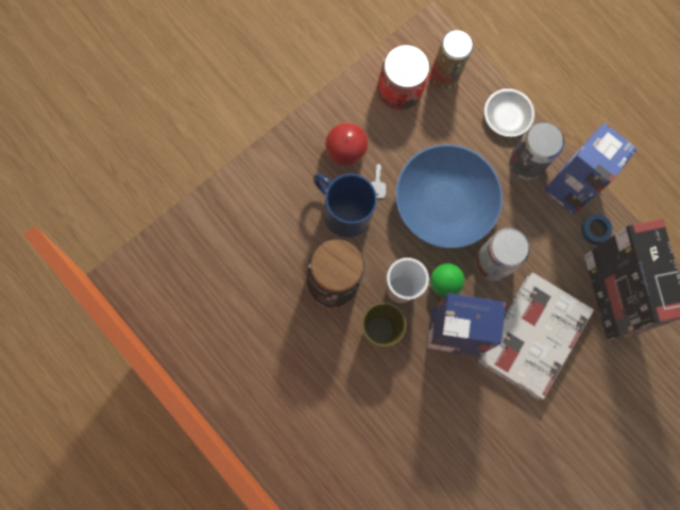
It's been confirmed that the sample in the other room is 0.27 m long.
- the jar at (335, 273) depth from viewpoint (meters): 1.48
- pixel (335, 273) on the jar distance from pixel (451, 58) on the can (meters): 0.42
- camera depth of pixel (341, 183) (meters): 1.6
